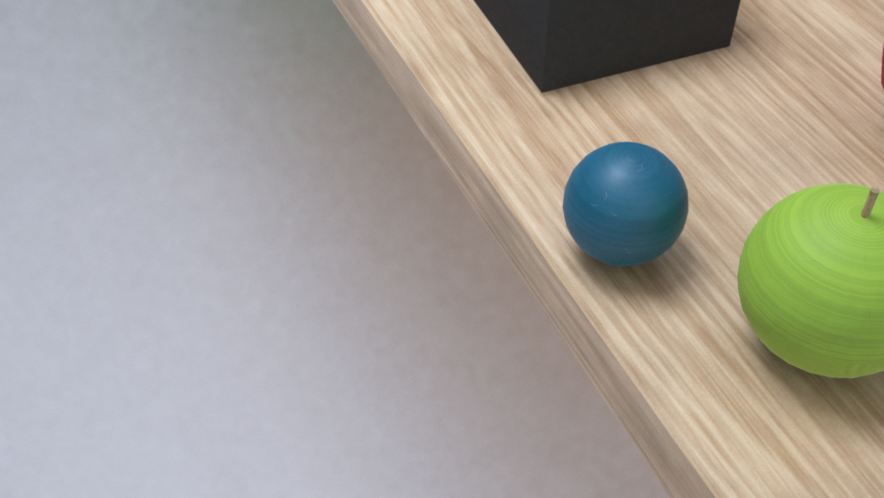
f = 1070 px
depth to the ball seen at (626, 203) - 34.9 centimetres
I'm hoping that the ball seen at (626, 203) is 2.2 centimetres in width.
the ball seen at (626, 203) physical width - 4.1 centimetres
